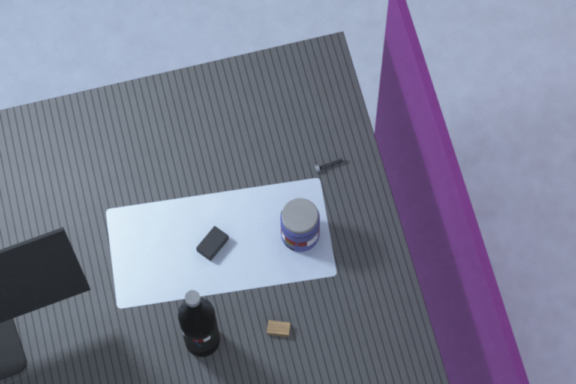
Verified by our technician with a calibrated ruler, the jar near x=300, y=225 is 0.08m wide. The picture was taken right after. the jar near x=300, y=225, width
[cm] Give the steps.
Actual span = 8.0 cm, as given
No estimate is needed, so the answer is 8.0 cm.
